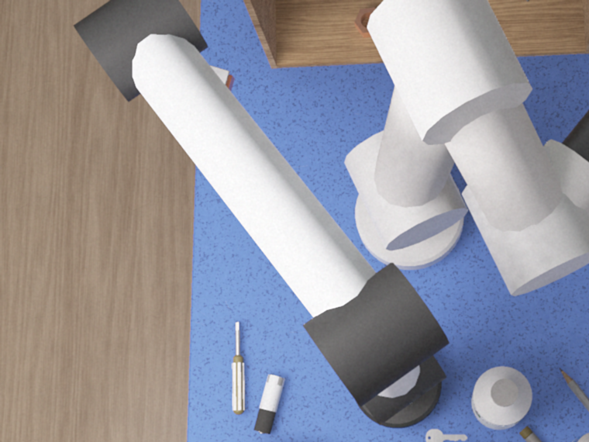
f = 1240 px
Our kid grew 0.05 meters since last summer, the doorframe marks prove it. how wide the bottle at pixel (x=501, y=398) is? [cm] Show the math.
Distance ~ 139.2 cm
Edges: (478, 420), (523, 375)
Span in the image = sqrt((523 - 478)**2 + (420 - 375)**2) = 64 px
Actual span = distance * span in the image / focal length = 139.2 * 64 / 1240 = 7.2 cm
